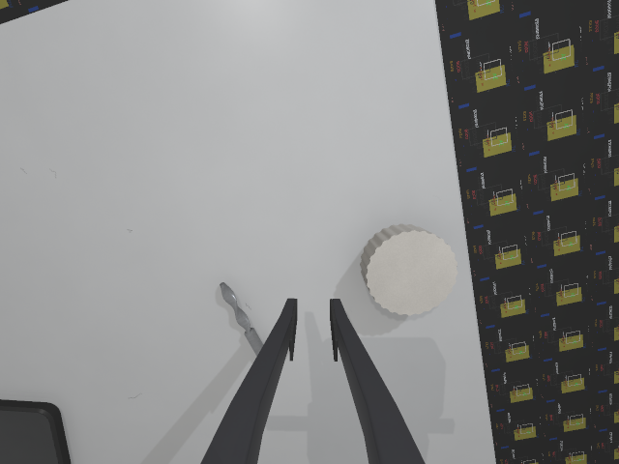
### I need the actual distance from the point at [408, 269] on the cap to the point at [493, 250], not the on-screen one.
Straight line: 43 inches.

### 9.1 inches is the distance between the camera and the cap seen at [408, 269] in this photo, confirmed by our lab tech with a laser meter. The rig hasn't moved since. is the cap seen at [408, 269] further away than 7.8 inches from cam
Yep.

